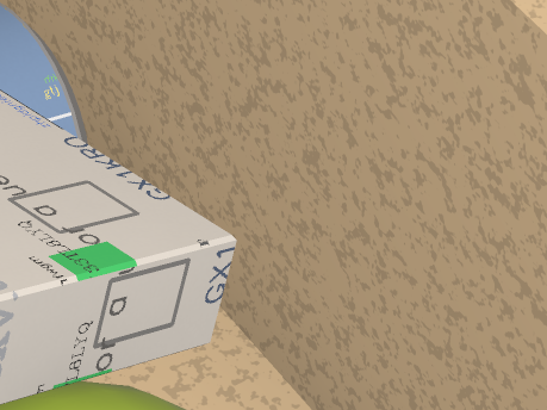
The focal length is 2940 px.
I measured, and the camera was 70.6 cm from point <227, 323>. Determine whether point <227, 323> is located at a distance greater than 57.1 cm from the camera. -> Yep
